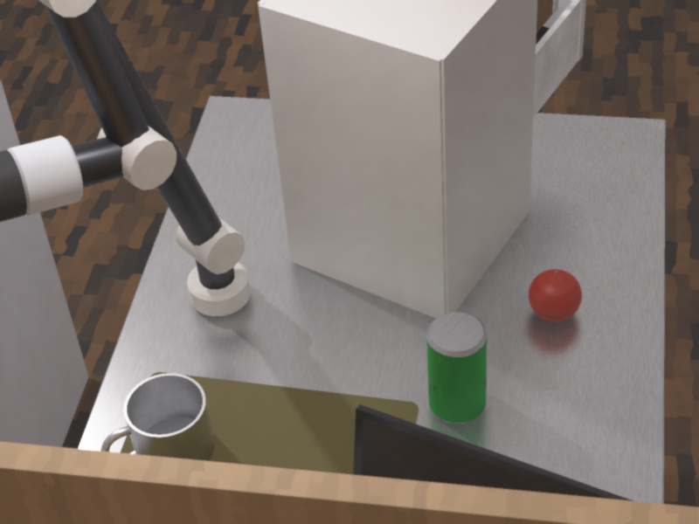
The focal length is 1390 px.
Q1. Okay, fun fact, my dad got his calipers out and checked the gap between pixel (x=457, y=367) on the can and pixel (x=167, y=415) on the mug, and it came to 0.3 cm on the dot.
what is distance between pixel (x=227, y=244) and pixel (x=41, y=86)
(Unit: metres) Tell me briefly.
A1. My estimate is 1.7 metres.

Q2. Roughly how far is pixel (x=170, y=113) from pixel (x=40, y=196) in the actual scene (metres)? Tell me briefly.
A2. 1.8 metres or so.

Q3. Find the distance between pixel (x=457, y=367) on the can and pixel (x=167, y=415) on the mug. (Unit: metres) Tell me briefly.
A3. 0.3 cm can't be right. It looks like about 0.3 metres.

